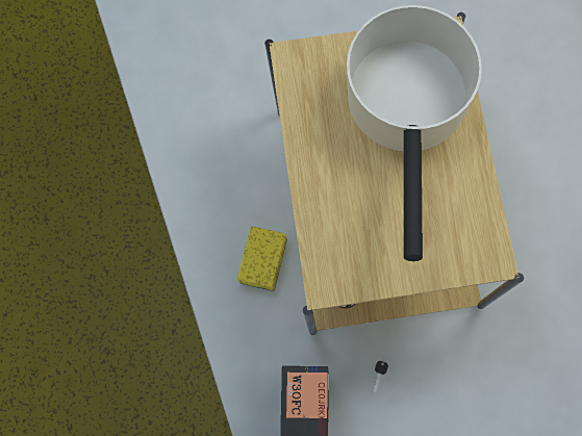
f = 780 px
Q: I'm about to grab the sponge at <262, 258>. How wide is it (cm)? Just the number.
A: 6
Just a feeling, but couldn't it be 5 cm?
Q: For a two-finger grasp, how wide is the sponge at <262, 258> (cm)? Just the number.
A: 6
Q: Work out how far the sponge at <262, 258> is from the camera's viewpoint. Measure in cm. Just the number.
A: 125.6
